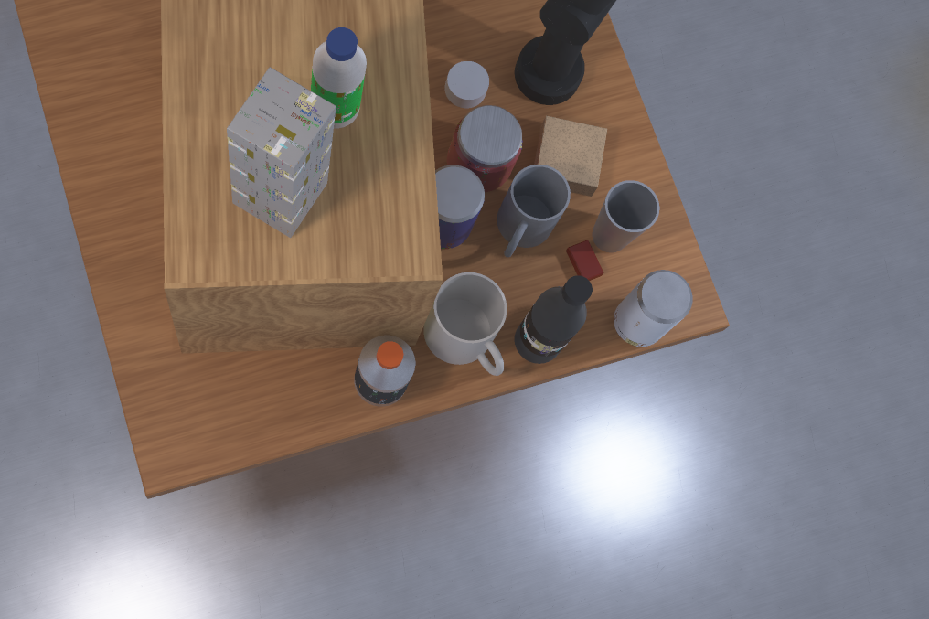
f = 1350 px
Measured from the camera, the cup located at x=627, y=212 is 1.7 meters away.
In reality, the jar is 0.08 meters wide.
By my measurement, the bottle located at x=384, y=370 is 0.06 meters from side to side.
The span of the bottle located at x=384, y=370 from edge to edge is 0.06 meters.
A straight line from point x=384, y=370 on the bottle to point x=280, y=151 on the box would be 0.38 meters long.
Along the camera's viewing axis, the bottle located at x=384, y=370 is 1.46 meters out.
